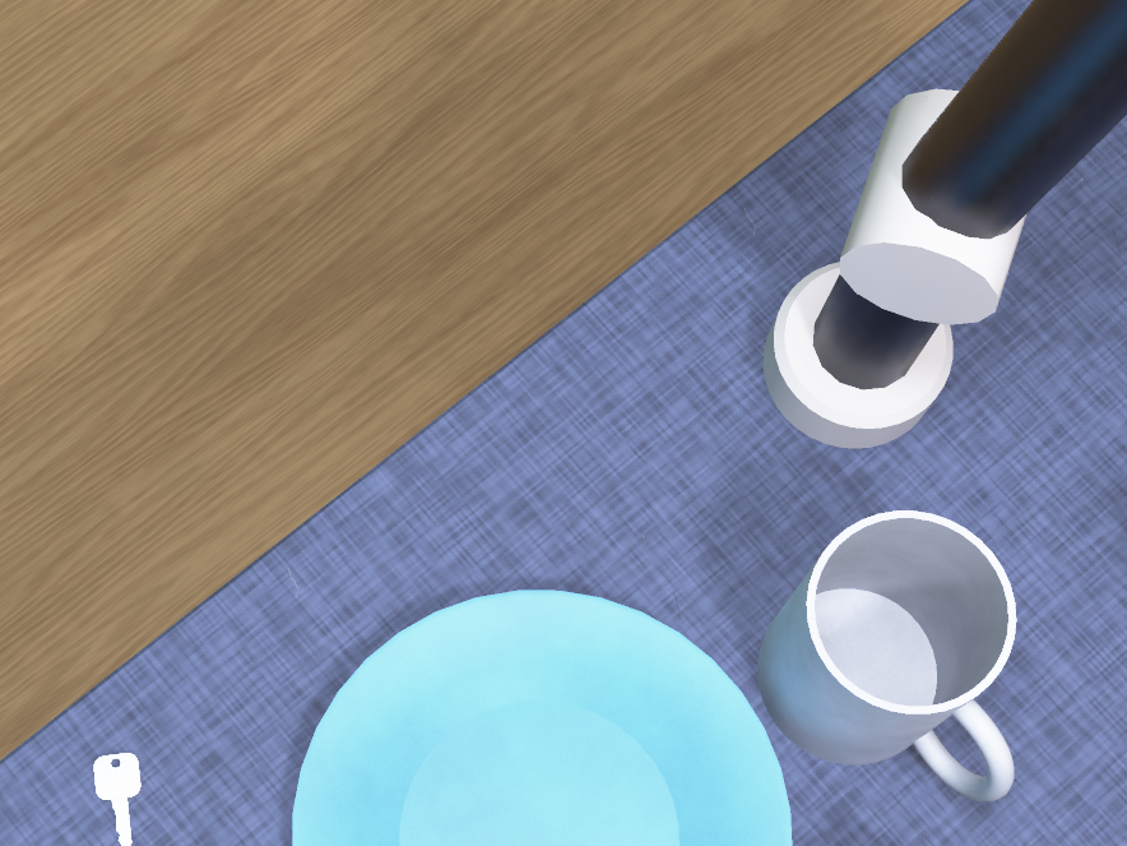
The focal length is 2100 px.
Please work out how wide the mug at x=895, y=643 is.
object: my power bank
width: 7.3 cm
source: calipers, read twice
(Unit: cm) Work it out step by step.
Distance from the camera ≈ 80.1 cm
Endpoints: (780, 610), (1001, 669)
Span in the image = √((1001 − 780)² + (669 − 610)²) = 229 px
True span = distance from the camera × span in the image / focal length = 80.1 × 229 / 2100 = 8.7 cm
